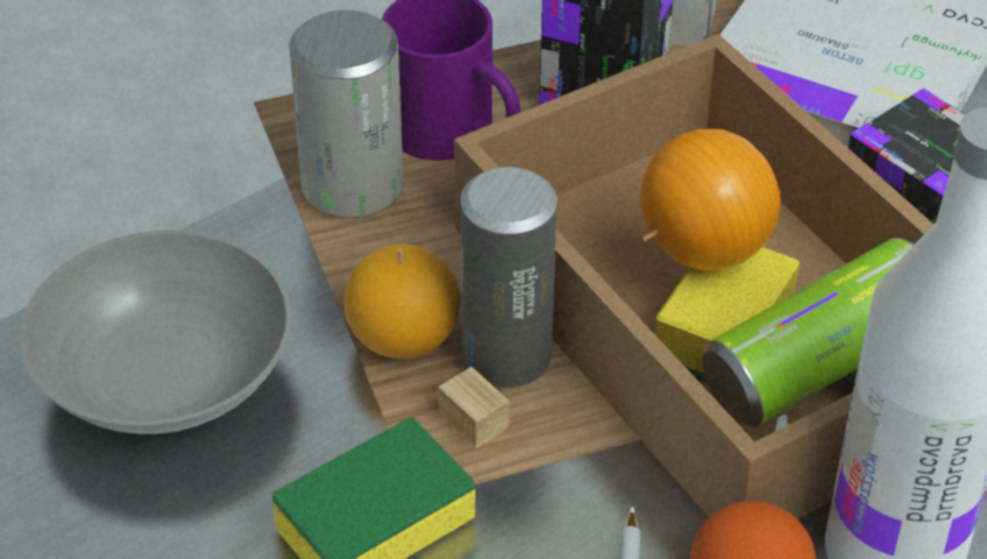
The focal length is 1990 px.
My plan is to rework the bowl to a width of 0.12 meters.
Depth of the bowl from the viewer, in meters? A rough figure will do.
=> 1.2 meters
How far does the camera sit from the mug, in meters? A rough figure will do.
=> 1.27 meters
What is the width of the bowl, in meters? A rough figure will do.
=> 0.15 meters
